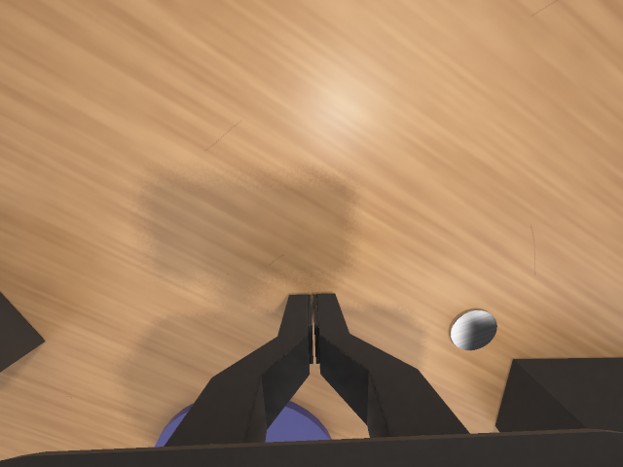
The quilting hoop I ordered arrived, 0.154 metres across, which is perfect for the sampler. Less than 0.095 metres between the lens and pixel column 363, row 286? no
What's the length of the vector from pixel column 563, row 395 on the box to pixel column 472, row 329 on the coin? 0.04 metres
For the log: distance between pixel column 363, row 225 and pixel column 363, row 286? 0.029 metres
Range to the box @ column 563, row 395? 0.106 metres
